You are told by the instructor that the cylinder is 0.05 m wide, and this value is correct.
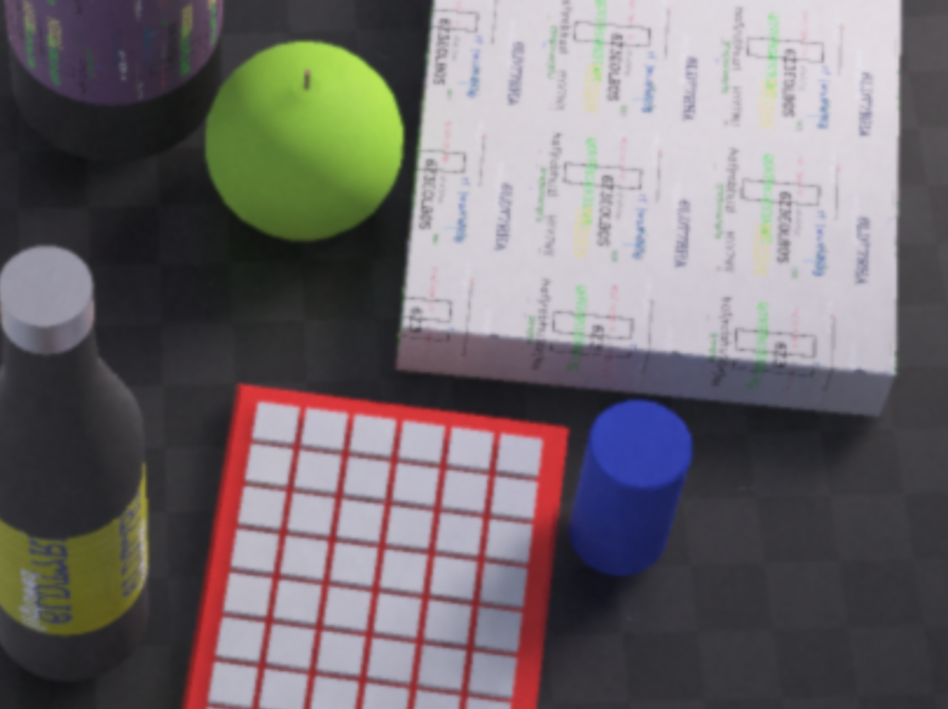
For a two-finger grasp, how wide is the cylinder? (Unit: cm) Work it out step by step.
True size = 5.0 cm (your figure)
So the width is 5.0 cm.
